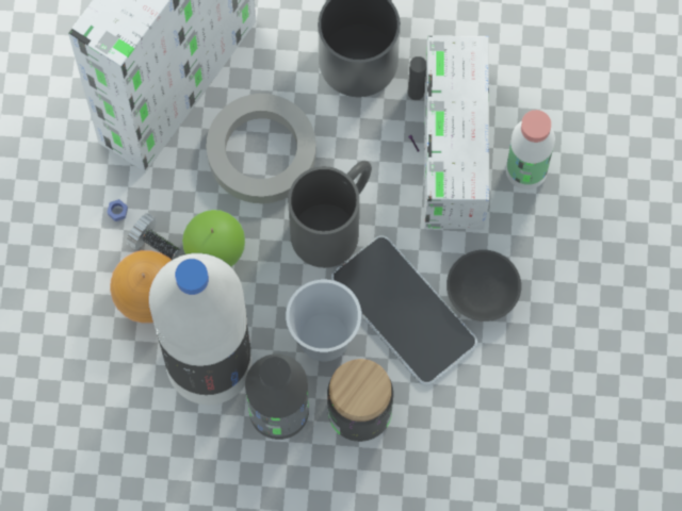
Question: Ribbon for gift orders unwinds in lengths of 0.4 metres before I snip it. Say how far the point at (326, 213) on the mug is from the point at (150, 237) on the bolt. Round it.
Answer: 0.2 metres.

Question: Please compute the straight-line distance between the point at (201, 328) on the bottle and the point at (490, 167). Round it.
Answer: 0.5 metres.

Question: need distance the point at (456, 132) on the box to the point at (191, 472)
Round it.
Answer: 0.4 metres.

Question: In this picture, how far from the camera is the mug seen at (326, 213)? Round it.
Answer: 2.5 metres.

